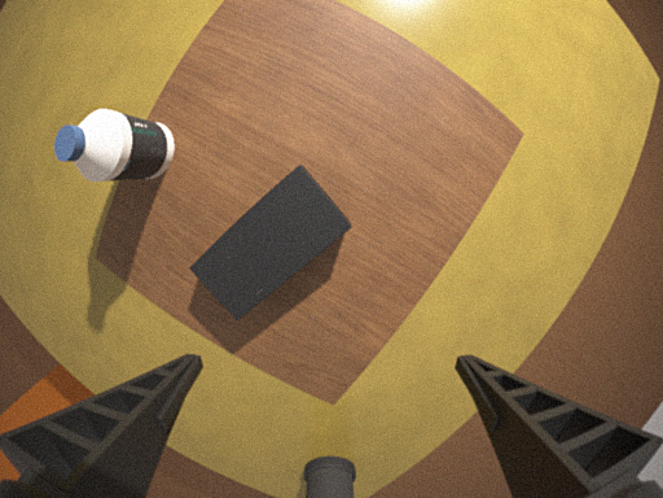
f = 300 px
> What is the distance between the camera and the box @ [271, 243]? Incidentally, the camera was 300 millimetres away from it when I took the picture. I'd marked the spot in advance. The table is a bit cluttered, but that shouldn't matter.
300 millimetres
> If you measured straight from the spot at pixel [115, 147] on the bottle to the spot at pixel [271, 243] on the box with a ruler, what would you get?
185 millimetres
